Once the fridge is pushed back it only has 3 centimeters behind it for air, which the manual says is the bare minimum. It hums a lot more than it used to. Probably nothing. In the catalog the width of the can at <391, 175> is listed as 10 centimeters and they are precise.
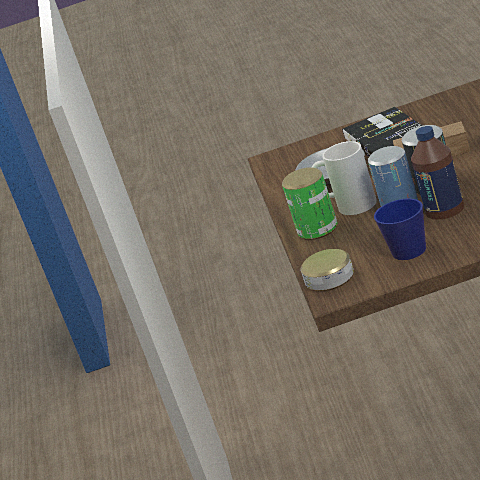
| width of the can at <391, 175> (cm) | 10 |
